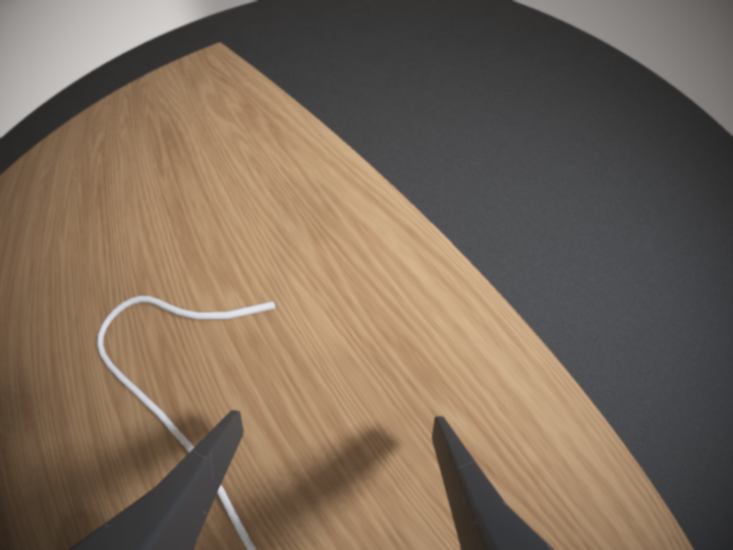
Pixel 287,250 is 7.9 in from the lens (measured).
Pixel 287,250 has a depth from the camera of 7.9 in.
